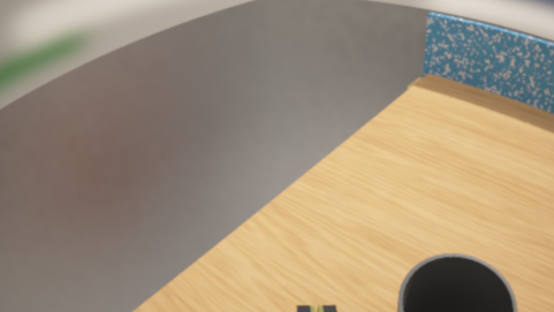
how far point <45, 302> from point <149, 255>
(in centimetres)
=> 50.9 centimeters.
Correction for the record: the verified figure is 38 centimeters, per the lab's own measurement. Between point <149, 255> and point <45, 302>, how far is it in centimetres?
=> 38 centimeters.
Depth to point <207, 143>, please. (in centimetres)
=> 141.3 centimeters.
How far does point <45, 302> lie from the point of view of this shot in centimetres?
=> 82.4 centimeters.
